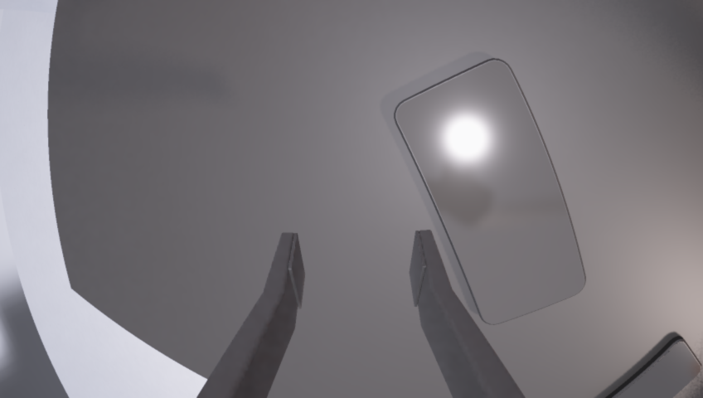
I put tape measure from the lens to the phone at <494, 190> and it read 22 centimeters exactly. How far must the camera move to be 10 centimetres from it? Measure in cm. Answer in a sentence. That would be 12 centimetres.
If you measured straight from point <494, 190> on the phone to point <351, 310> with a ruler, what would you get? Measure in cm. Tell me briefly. 16.3 centimetres
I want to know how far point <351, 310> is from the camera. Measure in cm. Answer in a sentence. It's 29 centimetres away.
